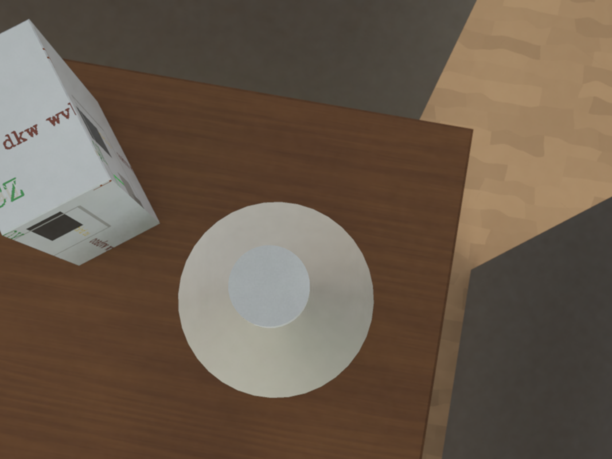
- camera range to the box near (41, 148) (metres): 0.496
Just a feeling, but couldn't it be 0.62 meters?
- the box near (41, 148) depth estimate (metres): 0.496
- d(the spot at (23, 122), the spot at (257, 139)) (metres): 0.206
